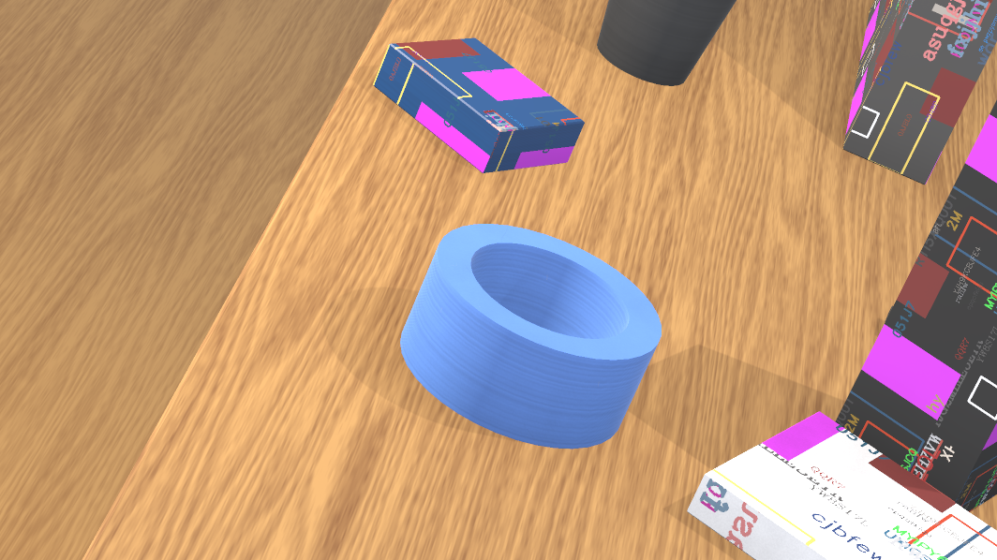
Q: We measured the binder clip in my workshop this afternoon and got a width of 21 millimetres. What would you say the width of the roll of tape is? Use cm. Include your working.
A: Distance: about 122.2 cm
Opposite edges: (421, 288), (638, 385)
Apparent size = sqrt((638 - 421)^2 + (385 - 288)^2) = 238 px
Focal length: about 2770 px
Real size = distance * apparent size / focal length = 122.2 * 238 / 2770 = 10.5 cm
